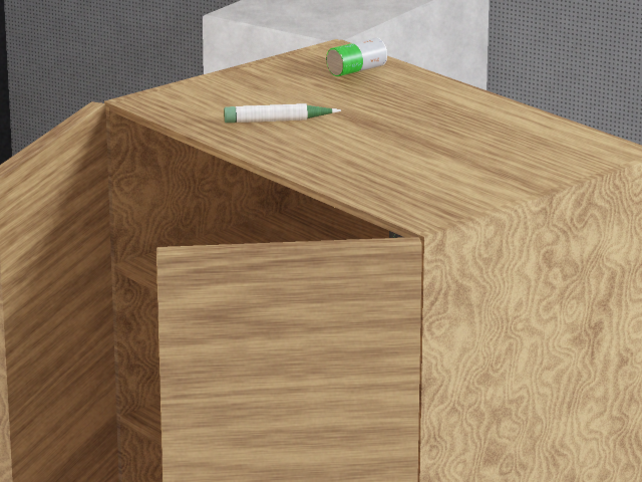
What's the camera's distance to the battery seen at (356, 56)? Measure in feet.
7.1 feet
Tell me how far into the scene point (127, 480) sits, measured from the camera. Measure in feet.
7.4 feet
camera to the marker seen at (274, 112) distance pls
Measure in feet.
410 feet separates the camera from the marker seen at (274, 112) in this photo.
410 feet can't be right. It looks like about 6.8 feet.
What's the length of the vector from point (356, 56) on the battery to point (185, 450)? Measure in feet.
1.5 feet
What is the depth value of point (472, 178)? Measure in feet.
6.4 feet
